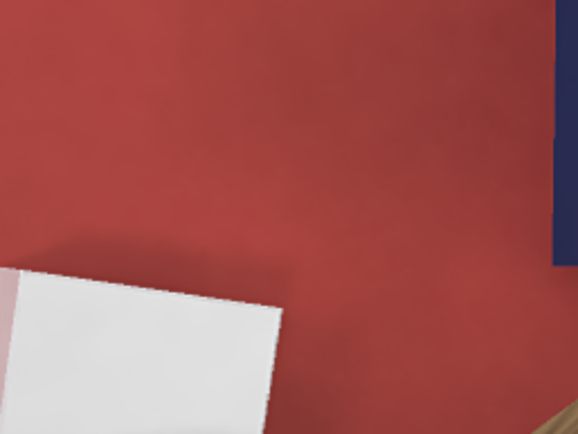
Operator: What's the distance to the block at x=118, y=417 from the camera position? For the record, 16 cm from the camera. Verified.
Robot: 16 cm
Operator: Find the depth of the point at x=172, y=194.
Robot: roughly 21.4 cm
